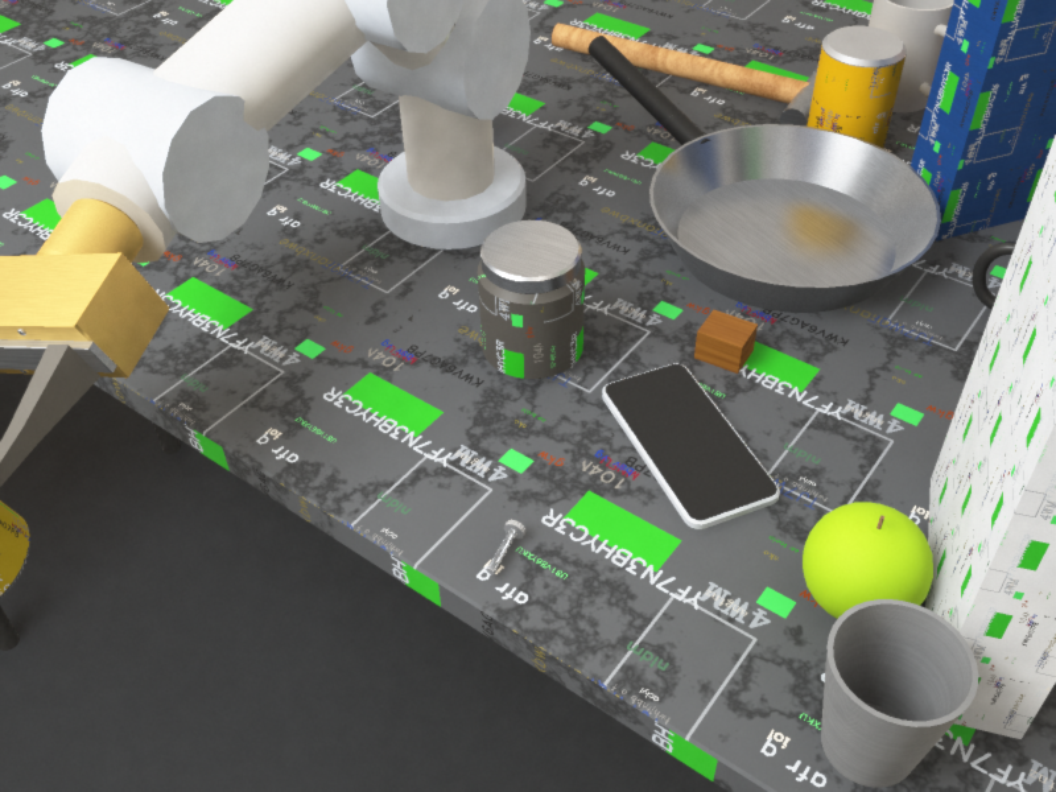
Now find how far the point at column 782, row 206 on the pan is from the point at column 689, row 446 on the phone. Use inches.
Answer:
12.5
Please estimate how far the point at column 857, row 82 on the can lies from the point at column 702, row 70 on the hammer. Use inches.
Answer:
8.2
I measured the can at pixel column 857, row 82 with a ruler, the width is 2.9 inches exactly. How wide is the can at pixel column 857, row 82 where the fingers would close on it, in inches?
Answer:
2.9
